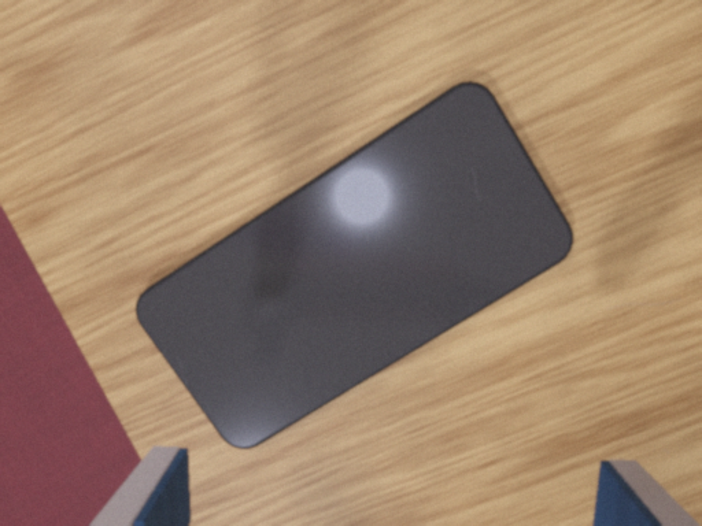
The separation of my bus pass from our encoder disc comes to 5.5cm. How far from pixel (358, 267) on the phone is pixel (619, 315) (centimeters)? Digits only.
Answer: 9.7
